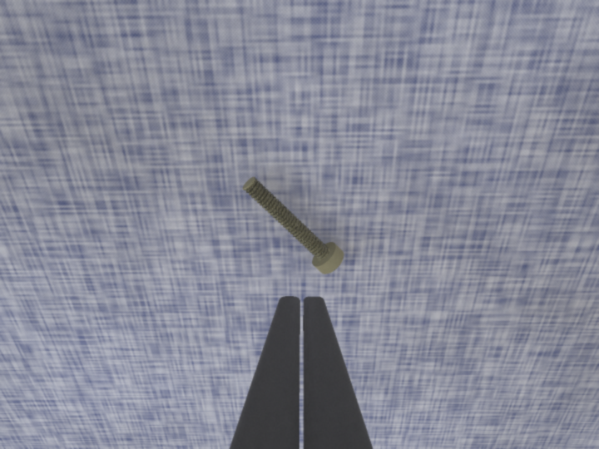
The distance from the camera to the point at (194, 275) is 17.8 cm.
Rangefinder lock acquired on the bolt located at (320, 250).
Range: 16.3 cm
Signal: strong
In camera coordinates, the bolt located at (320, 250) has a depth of 16.3 cm.
